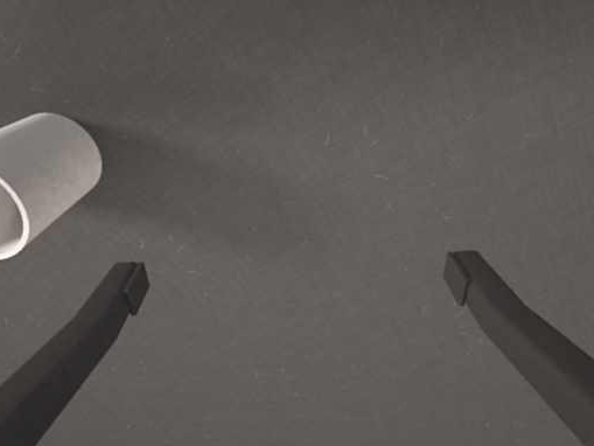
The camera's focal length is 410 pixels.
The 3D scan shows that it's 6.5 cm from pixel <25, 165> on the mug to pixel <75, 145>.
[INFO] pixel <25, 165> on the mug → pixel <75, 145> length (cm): 6.5
